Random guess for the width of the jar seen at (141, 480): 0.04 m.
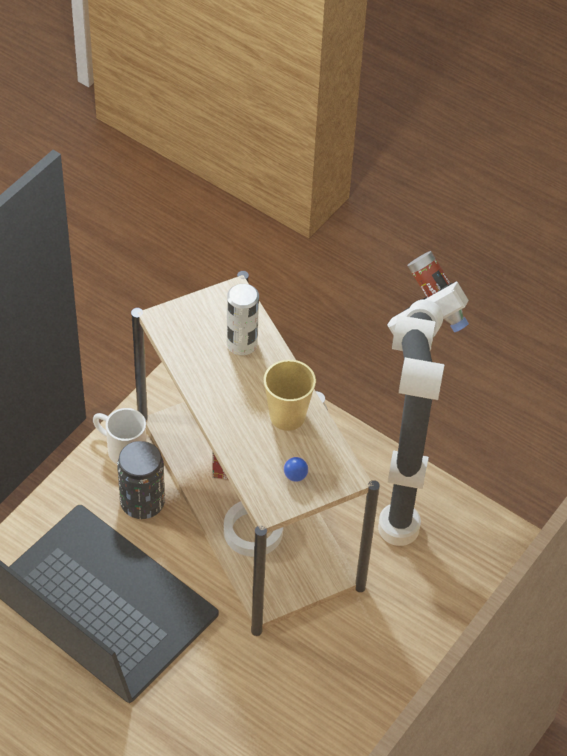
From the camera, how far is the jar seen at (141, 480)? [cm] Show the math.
Physical size ≈ 8.2 cm
Edges: (118, 480), (164, 478)
Size in pixels = √((164 − 118)² + (480 − 478)²) = 46 px
Focal length ≈ 1760 px
Depth = focal length × physical size ÷ size in pixels = 1760 × 8.2 ÷ 46 = 313.7 cm
